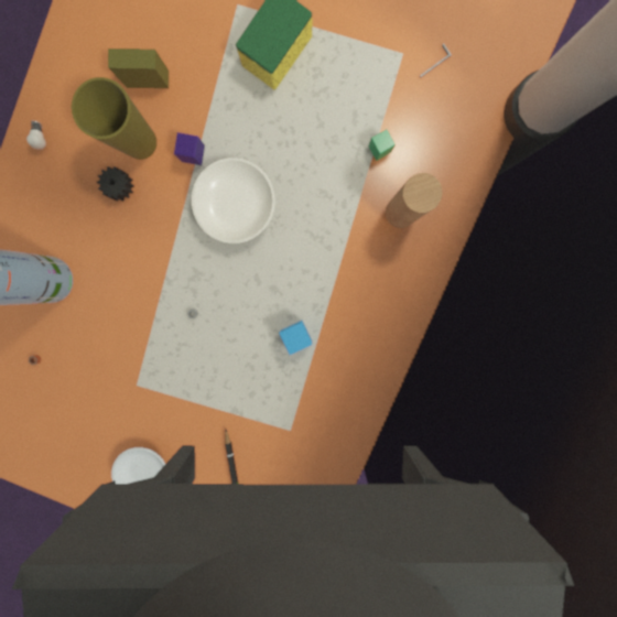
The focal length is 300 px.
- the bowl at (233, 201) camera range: 419 millimetres.
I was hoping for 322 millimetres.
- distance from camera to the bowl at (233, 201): 419 millimetres.
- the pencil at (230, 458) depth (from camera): 435 millimetres.
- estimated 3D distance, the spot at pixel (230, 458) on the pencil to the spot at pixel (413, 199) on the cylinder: 420 millimetres.
